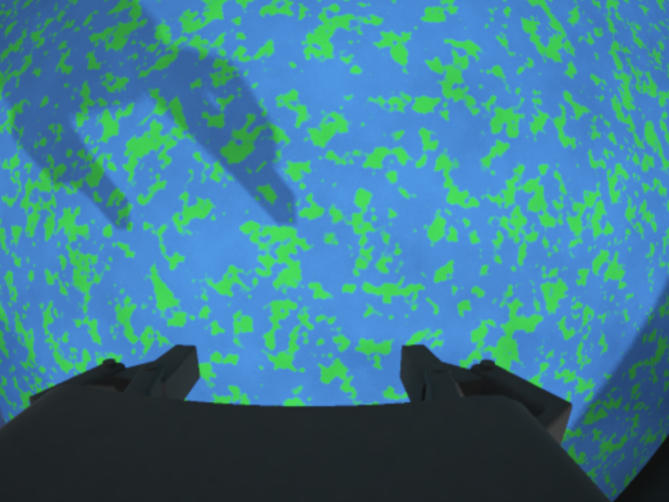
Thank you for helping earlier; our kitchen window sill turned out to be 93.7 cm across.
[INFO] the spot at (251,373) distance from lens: 16.2 cm.
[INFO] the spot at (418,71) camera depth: 15.2 cm.
